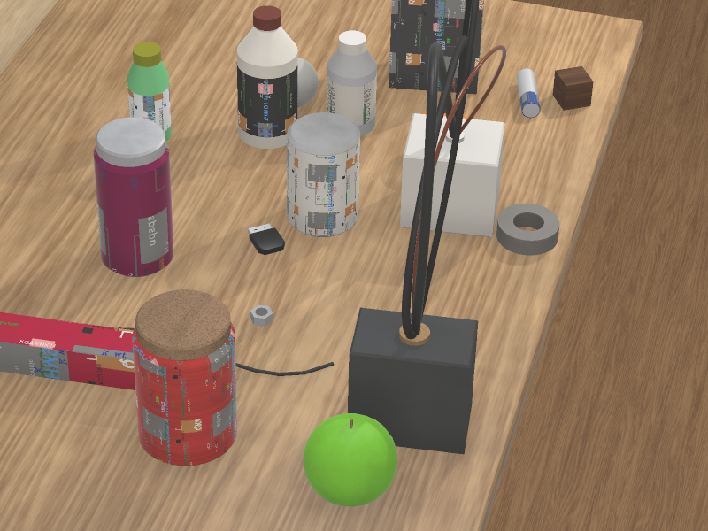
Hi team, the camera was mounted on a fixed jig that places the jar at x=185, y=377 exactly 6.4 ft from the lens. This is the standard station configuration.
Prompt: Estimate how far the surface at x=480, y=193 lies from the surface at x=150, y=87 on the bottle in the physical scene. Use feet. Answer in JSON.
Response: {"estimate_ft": 1.4}

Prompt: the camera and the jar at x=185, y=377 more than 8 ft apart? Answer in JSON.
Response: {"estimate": false}

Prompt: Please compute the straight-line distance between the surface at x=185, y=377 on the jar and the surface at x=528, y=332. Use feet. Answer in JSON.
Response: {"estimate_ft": 1.5}

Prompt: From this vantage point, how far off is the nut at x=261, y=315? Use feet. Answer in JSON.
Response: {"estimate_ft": 7.3}

